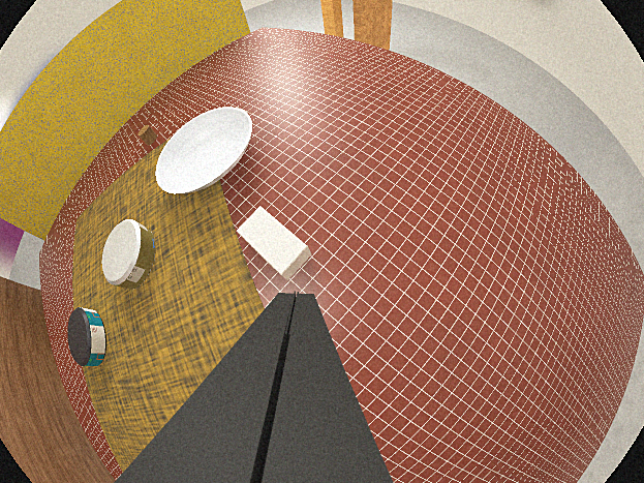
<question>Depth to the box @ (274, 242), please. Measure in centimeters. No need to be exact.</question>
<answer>20</answer>
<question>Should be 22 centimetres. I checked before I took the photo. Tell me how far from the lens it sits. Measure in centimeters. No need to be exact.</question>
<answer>22</answer>
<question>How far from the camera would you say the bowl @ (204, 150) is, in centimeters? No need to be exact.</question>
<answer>31</answer>
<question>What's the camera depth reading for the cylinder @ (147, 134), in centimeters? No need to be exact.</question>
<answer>33</answer>
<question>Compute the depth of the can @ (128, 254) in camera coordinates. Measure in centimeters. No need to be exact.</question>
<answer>22</answer>
